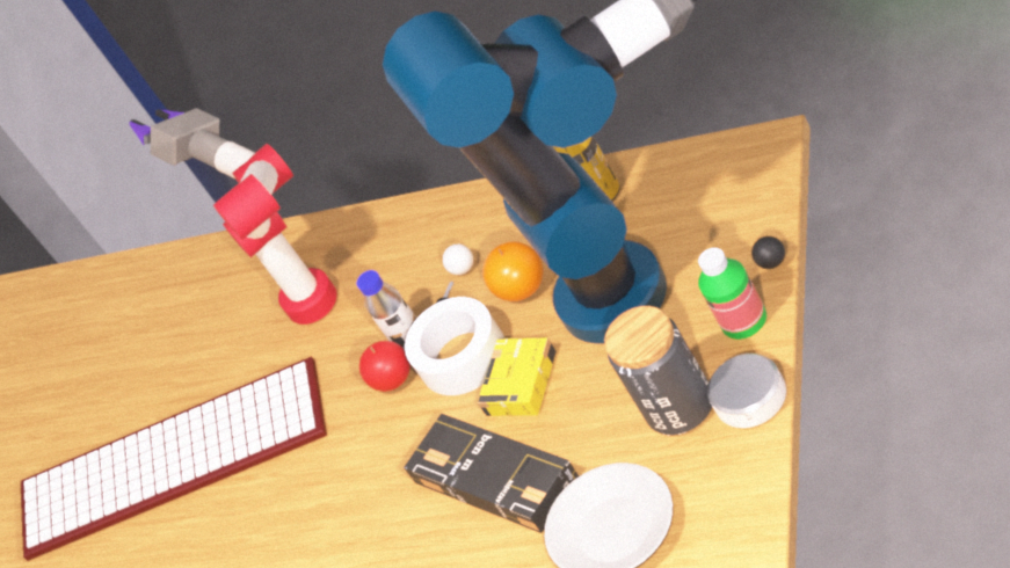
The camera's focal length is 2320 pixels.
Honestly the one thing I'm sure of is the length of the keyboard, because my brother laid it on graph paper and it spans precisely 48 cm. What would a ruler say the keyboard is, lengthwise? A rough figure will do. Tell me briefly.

According to the information above, 48 cm.

